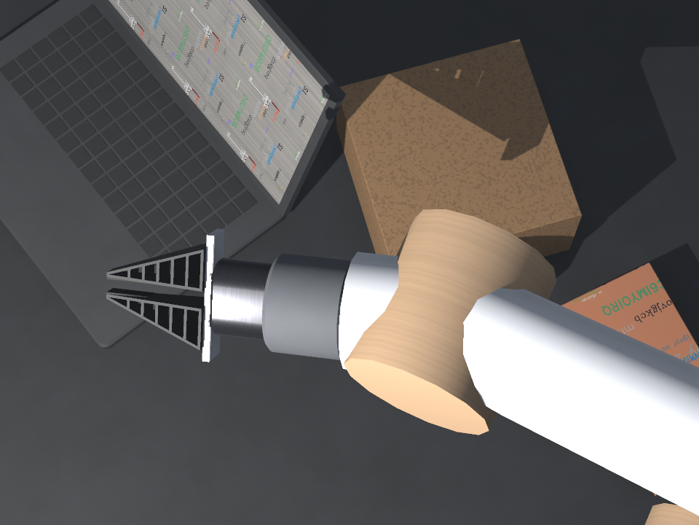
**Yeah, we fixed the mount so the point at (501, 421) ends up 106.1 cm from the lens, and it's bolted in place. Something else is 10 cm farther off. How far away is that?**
116.1 cm

